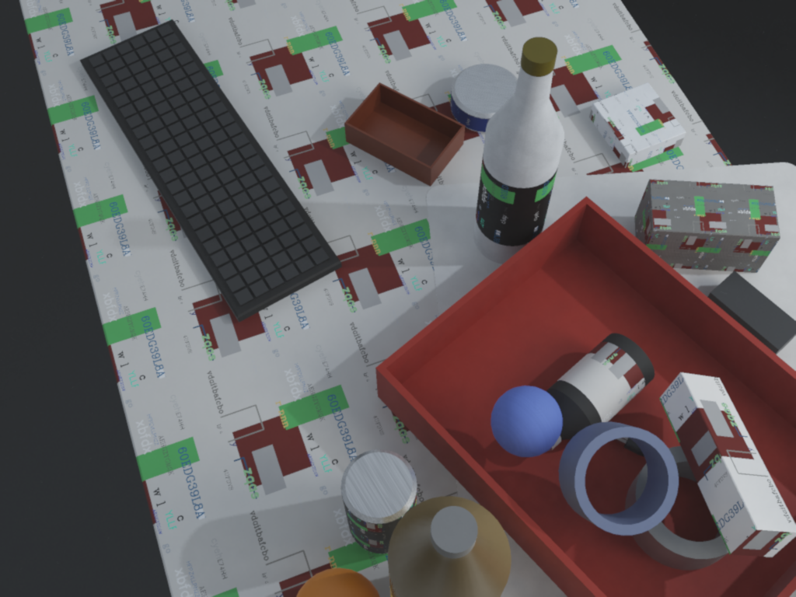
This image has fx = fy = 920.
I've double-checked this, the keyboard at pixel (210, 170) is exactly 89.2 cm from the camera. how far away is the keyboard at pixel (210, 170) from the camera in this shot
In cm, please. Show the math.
Depth ≈ 89.2 cm (as stated)
Answer: 89.2 cm
